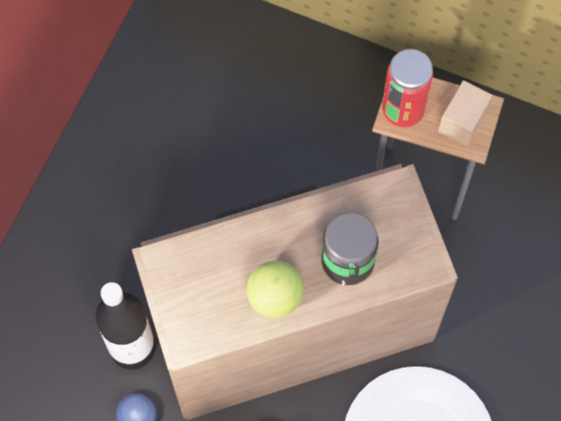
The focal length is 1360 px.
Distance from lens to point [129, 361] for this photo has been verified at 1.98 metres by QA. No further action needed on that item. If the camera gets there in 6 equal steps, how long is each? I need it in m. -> 0.33 metres
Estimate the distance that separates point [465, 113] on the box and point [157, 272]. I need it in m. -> 0.47 metres
